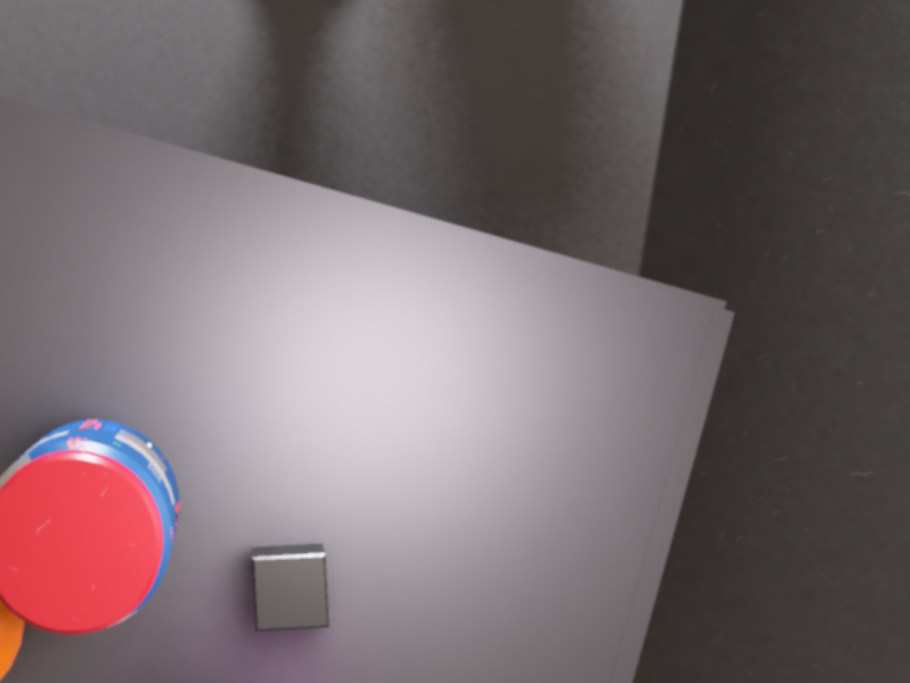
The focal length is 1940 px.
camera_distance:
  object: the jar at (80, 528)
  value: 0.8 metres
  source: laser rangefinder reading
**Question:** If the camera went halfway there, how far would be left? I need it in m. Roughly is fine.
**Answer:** 0.4 metres

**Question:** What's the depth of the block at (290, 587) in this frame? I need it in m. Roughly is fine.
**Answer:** 0.9 metres

